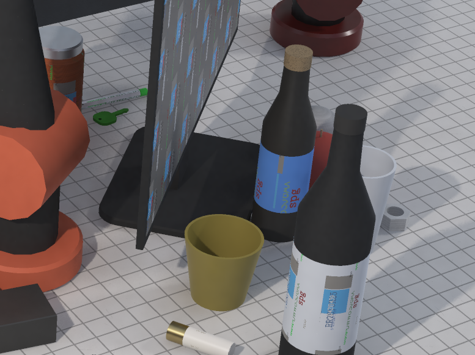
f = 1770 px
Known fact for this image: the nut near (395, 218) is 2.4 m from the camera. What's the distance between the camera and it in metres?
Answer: 2.4 m.
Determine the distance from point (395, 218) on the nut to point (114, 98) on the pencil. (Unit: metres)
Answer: Approx. 0.49 m.
